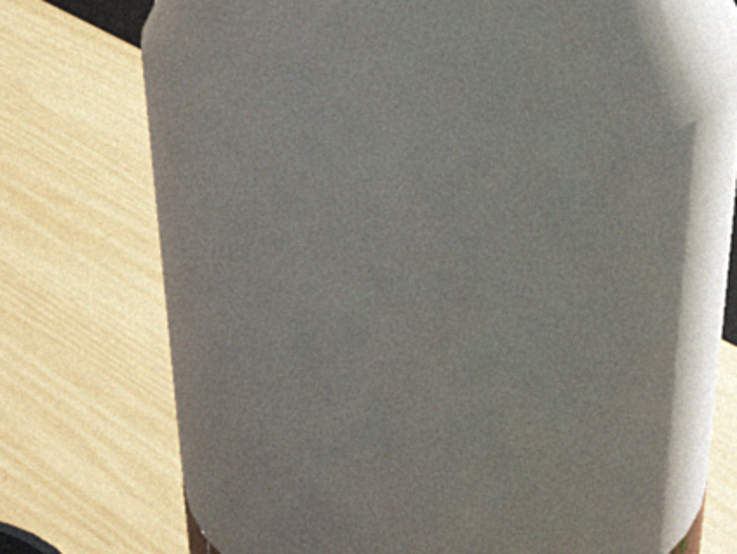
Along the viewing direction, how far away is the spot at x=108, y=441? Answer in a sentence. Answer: The spot at x=108, y=441 sits about 59.9 centimetres away.
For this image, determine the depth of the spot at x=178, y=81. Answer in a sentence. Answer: It's 27.4 centimetres away.
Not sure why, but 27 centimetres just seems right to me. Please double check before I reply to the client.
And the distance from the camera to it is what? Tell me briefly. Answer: Roughly 27.4 centimetres from the viewpoint.
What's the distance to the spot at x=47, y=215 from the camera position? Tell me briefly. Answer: 71.4 centimetres or so.
